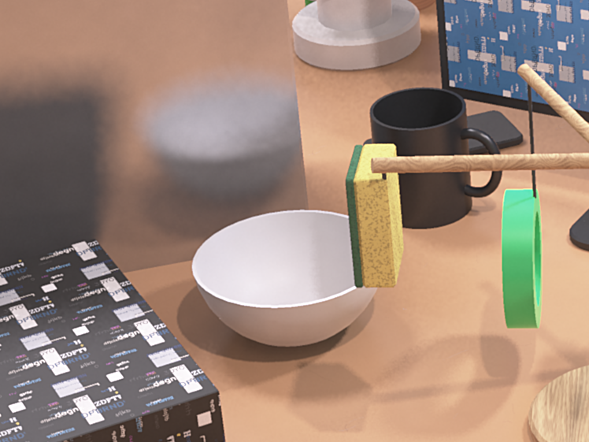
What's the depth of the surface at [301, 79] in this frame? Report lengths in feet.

7.8

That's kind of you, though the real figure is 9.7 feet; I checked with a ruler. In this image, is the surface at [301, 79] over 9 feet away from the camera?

yes

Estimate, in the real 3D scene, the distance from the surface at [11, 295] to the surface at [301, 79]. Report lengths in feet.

2.3

